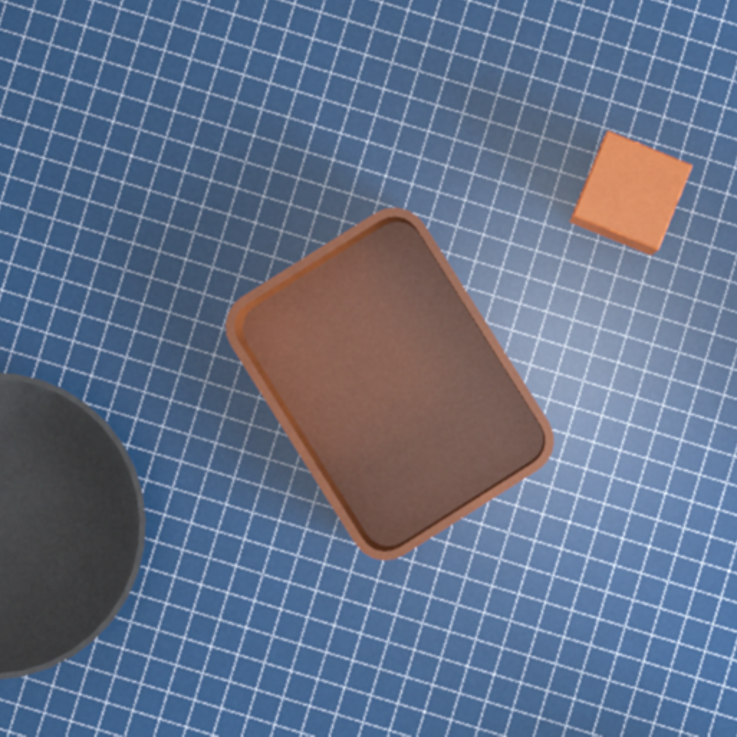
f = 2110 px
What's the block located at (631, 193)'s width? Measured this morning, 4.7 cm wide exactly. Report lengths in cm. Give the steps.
Physical span ≈ 4.7 cm, as given
So the width is 4.7 cm.
